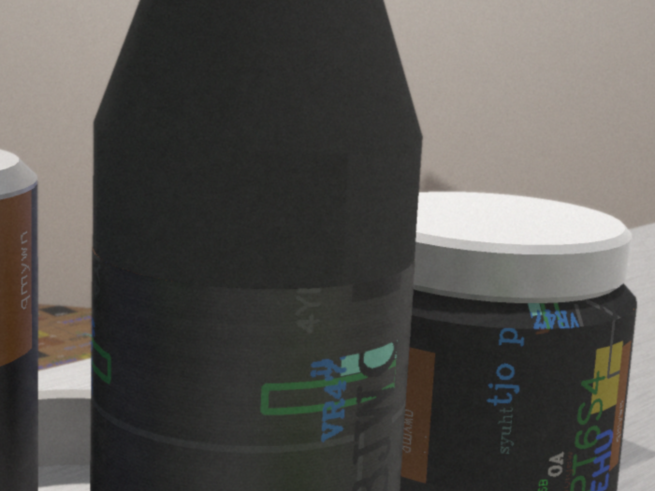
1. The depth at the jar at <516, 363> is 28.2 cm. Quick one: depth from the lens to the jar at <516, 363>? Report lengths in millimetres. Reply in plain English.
That's given as 282 mm.
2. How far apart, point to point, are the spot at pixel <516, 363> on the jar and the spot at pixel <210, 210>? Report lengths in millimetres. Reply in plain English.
I get 122 mm.
